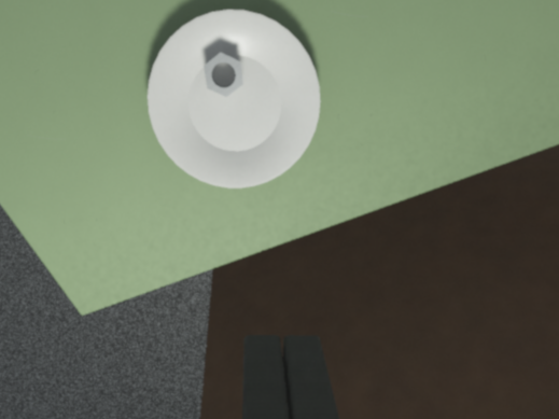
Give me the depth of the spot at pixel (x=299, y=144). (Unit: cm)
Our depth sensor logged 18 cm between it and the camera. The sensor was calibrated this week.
18 cm.
